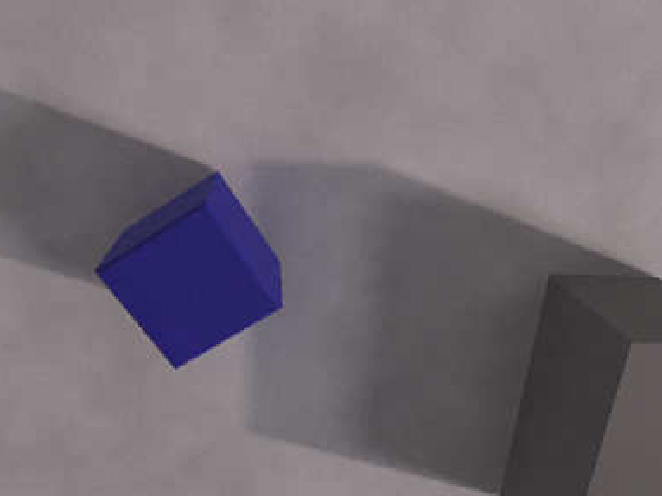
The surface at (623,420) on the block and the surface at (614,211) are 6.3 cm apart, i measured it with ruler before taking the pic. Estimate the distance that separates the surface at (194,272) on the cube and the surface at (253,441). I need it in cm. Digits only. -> 8.7
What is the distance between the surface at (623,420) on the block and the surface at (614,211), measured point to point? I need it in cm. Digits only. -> 6.3
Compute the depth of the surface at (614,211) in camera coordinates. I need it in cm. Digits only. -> 18.1
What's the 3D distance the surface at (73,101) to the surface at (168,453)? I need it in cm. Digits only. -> 12.2
